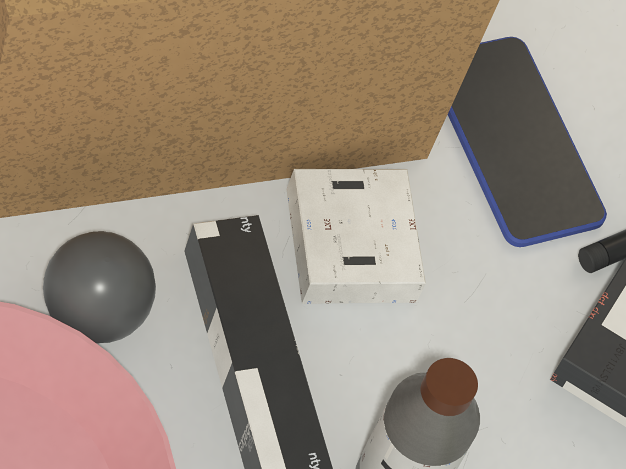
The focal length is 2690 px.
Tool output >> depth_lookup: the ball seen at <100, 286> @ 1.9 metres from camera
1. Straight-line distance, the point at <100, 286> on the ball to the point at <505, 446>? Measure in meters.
~0.33 metres
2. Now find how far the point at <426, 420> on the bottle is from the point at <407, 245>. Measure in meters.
~0.22 metres
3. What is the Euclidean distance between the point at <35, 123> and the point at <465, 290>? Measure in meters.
~0.37 metres
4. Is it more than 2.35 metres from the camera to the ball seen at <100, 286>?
no
